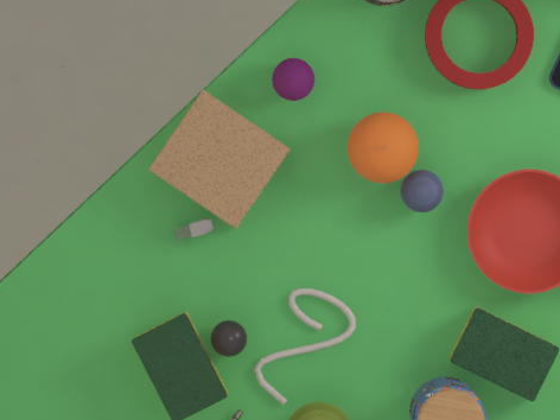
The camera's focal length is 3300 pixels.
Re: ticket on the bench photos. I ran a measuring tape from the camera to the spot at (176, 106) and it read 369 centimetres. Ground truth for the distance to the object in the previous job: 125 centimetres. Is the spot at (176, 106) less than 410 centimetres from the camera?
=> Yes.
